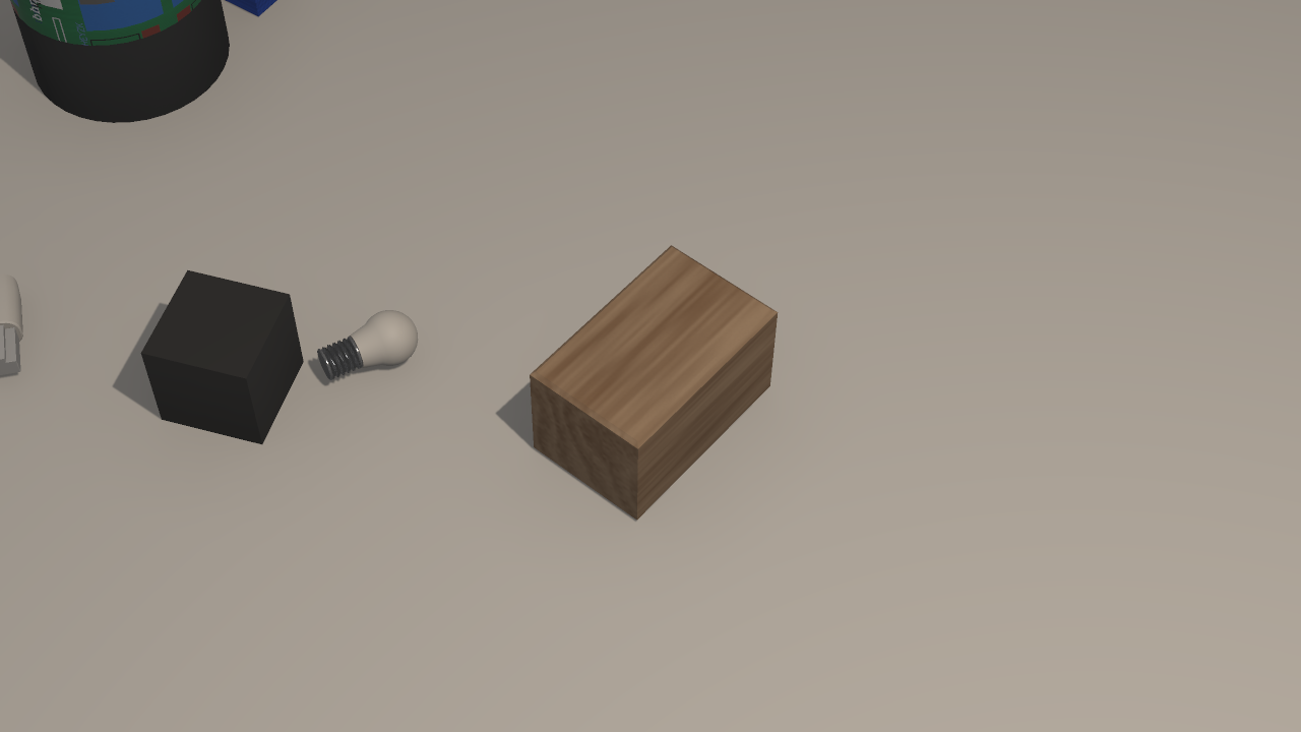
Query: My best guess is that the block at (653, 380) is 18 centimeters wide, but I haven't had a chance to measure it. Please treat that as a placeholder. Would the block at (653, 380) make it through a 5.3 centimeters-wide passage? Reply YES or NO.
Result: NO
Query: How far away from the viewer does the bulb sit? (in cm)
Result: 67.2 centimeters
